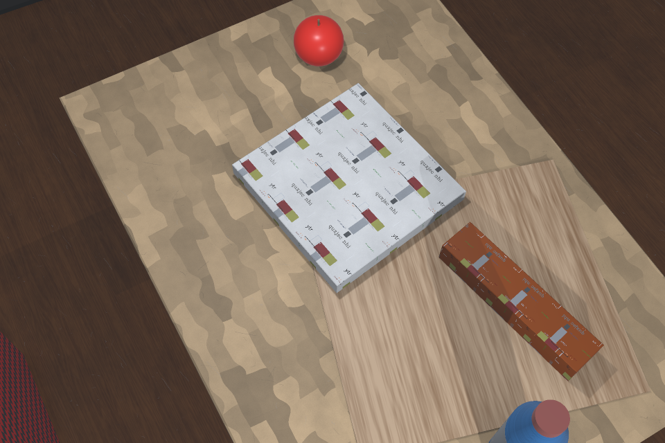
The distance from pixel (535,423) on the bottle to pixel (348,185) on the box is 37.7 centimeters.
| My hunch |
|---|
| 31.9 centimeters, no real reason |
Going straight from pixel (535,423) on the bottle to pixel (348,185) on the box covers 37.7 centimeters.
